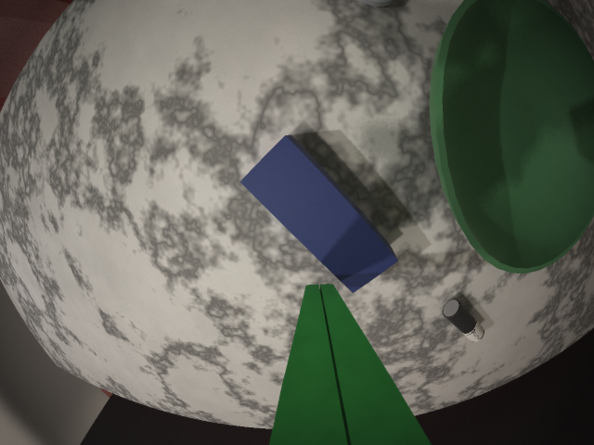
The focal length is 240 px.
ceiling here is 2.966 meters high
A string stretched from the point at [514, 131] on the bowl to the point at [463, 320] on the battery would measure 0.125 meters.
